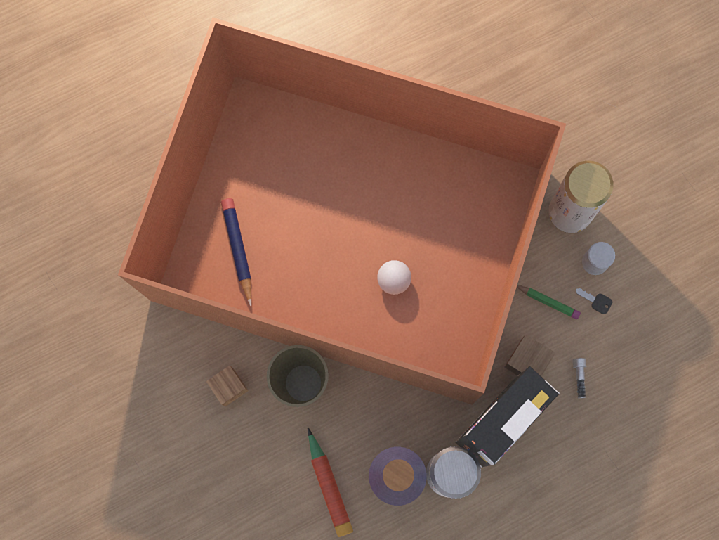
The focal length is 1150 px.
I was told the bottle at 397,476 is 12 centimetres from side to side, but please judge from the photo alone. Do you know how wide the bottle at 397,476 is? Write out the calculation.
Depth ≈ 117.6 cm
Opposite edges: (368, 476), (425, 476)
Apparent size = 425 − 368 = 57 px
Actual size = depth × apparent size / focal length = 117.6 × 57 / 1150 = 5.8 cm
